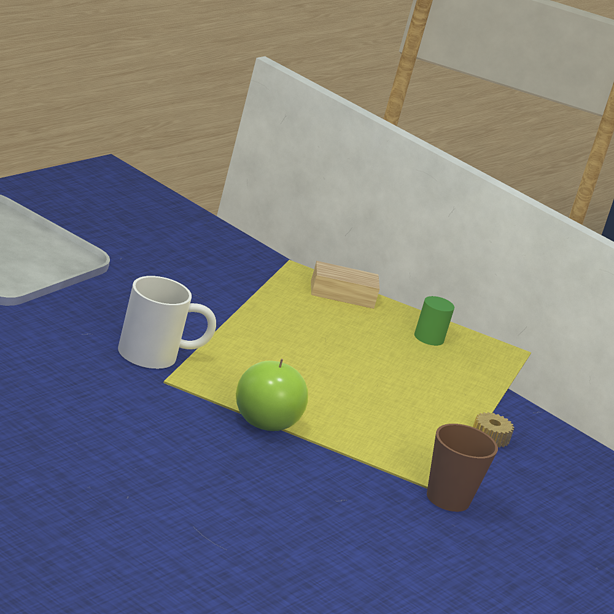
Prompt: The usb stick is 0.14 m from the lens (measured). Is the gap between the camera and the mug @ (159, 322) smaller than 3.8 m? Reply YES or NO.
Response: YES

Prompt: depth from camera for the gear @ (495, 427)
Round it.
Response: Close to 2.5 m.

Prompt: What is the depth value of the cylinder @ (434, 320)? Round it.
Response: About 2.7 m from the camera.

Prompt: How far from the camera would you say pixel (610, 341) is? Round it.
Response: It's 2.9 m away.

